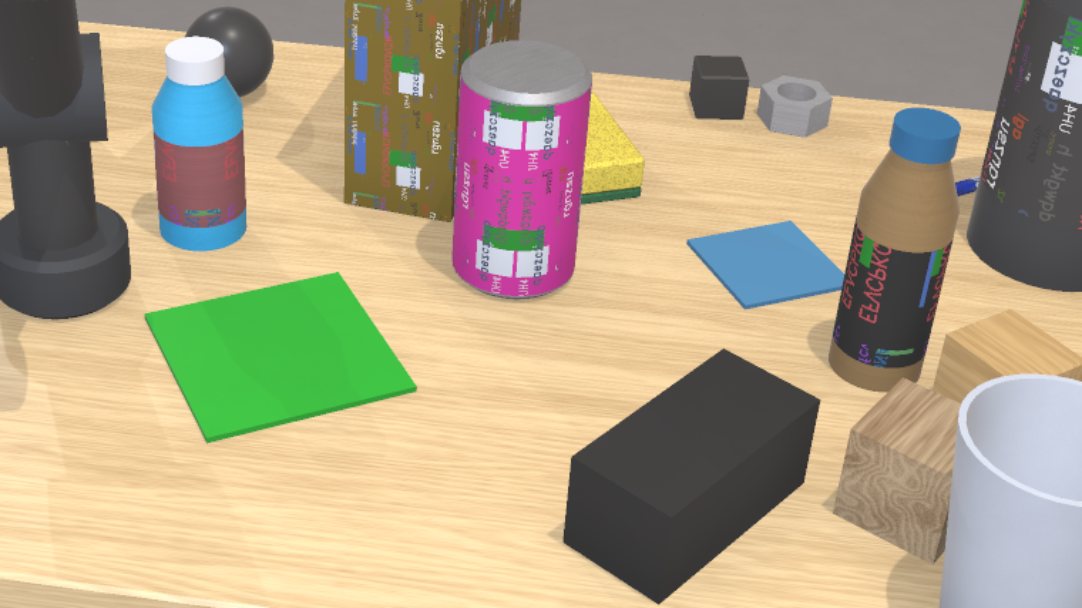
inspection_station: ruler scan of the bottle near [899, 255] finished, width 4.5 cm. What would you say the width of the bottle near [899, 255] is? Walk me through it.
Real size = 4.5 cm (from the question)
No estimate is needed, so the answer is 4.5 cm.
